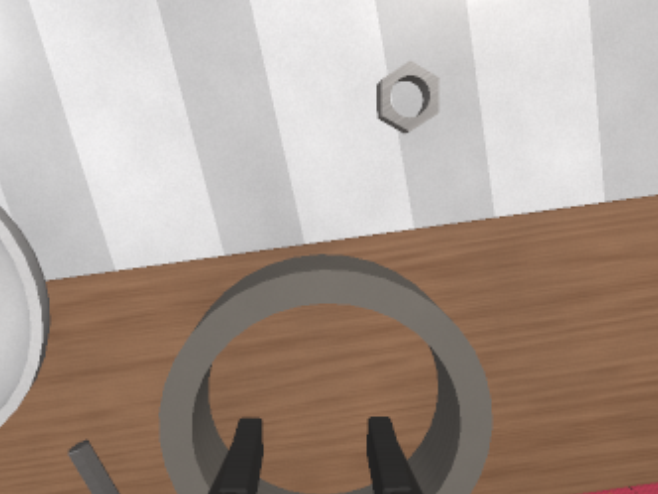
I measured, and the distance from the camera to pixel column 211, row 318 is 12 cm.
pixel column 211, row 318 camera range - 12 cm
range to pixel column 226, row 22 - 13.3 cm
